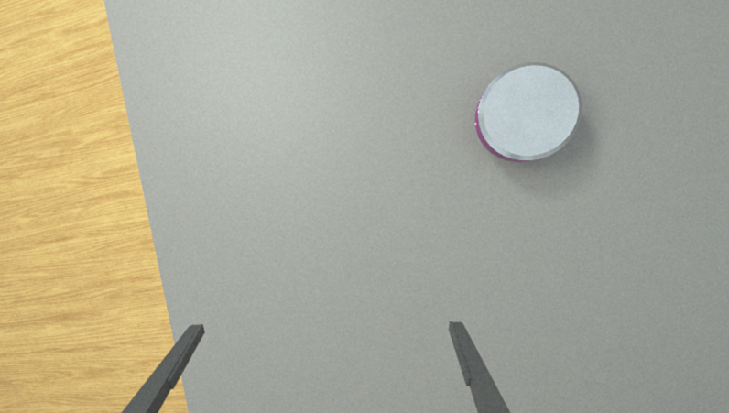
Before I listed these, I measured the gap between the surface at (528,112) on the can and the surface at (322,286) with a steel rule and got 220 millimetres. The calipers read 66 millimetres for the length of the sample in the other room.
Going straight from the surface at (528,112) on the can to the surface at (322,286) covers 220 millimetres.
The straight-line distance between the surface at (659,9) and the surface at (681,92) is 61 millimetres.
